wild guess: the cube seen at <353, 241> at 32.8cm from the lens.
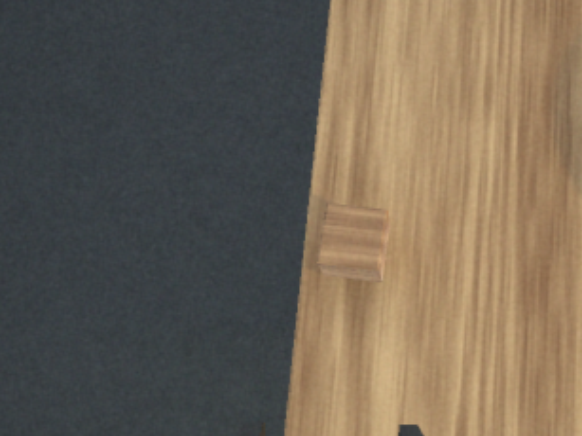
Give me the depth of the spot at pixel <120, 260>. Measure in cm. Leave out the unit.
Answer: 139.1
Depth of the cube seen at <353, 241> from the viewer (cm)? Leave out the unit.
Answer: 33.2
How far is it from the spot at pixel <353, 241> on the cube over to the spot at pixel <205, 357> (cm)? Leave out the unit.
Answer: 102
